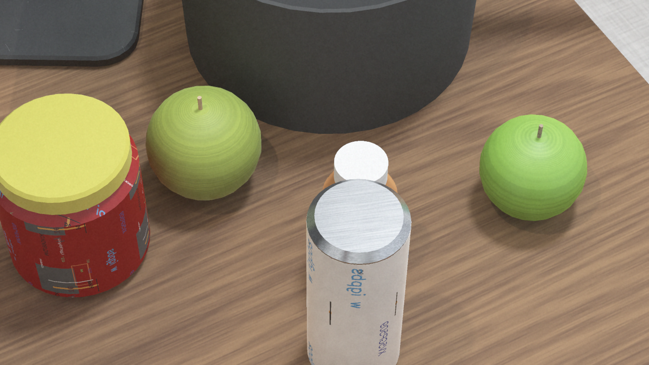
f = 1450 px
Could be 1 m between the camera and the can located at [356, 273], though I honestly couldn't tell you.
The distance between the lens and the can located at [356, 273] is 0.725 m.
